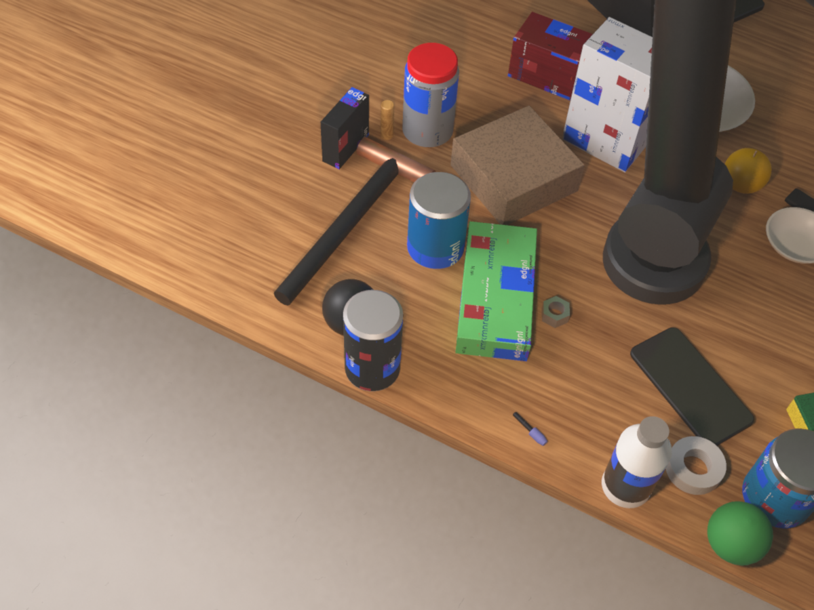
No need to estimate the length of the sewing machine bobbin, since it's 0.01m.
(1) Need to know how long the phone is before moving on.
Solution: About 0.15m.
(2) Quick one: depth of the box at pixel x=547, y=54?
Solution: About 1.45m.
